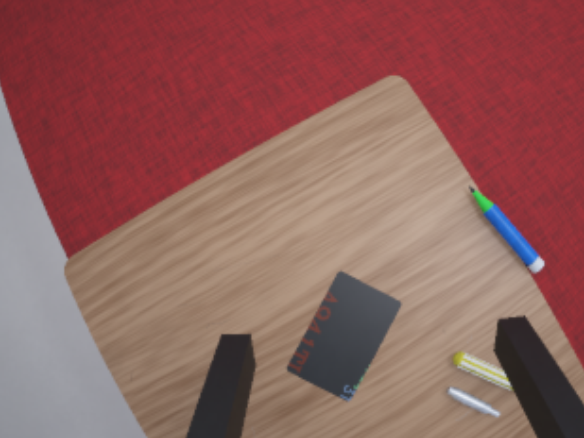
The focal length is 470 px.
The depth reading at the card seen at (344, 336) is 13.5 in.
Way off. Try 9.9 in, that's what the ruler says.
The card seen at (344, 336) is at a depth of 9.9 in.
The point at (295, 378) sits 9.9 in from the camera.
